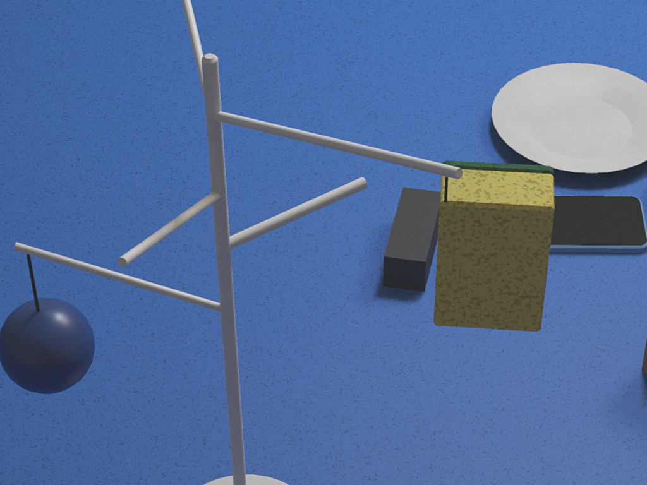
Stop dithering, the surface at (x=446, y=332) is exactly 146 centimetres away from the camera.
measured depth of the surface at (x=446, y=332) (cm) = 146
